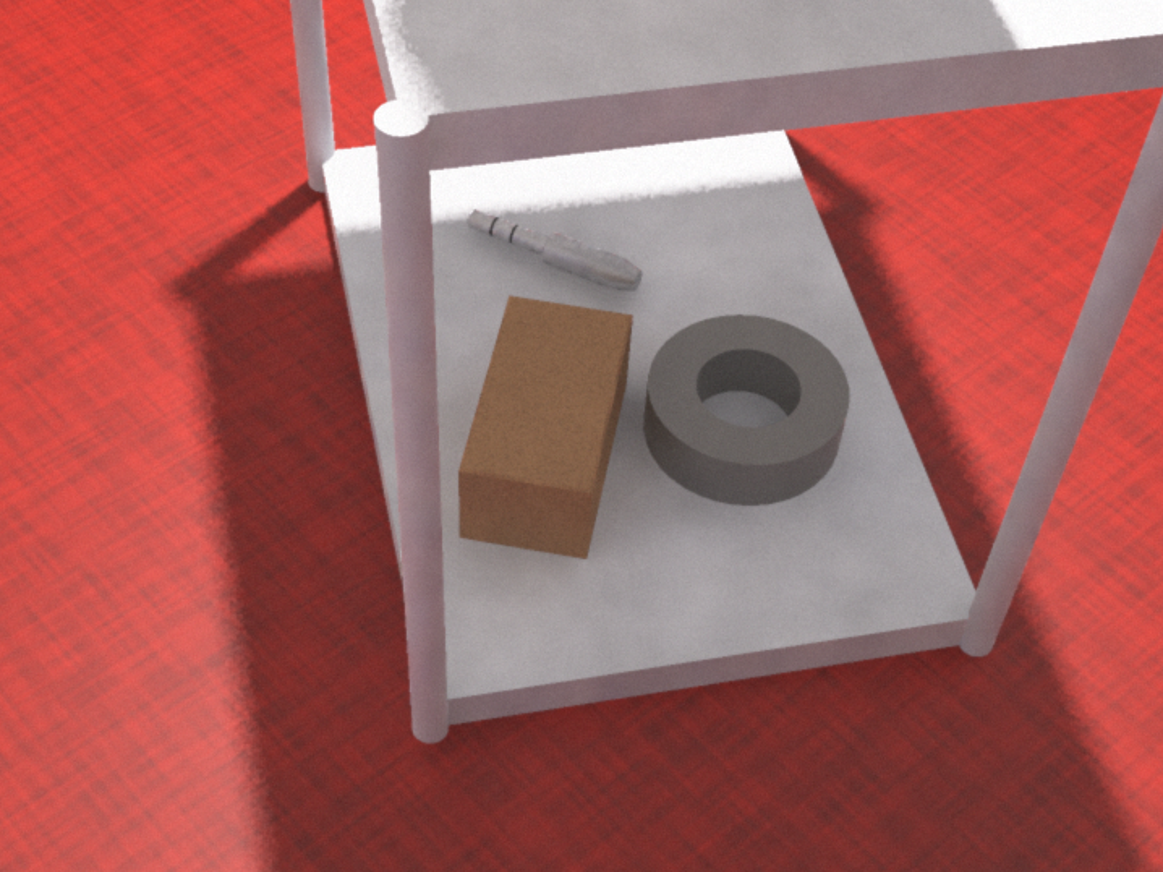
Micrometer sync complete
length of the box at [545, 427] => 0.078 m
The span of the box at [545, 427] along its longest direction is 0.078 m.
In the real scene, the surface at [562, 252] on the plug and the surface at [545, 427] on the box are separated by 0.1 m, point to point.
